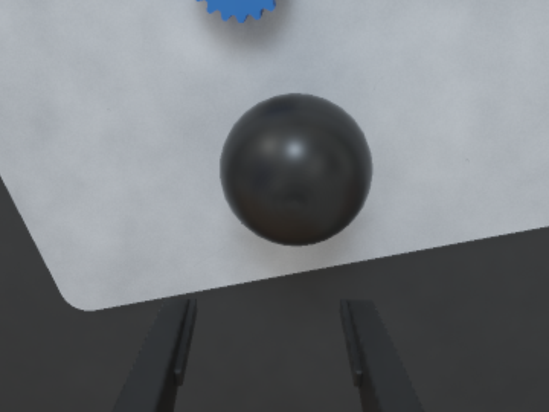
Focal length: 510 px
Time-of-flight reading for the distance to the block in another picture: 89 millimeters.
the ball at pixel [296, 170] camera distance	162 millimeters
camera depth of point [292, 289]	252 millimeters
